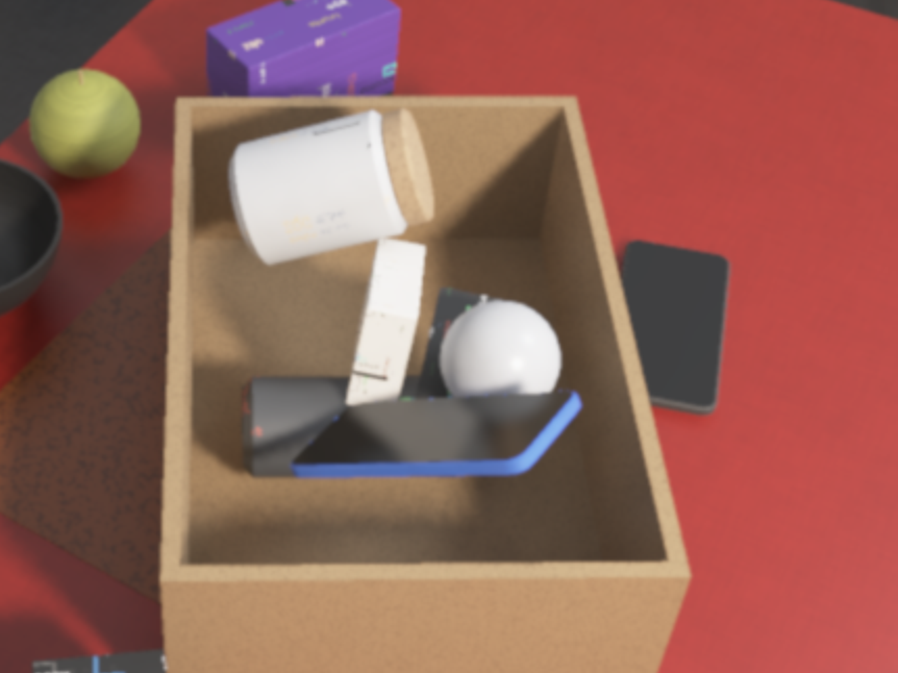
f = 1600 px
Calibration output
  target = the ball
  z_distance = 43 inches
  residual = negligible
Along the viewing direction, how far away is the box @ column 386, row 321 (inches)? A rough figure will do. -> 44
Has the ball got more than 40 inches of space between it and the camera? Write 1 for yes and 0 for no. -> 1
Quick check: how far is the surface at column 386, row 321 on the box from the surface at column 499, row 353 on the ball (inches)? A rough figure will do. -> 3
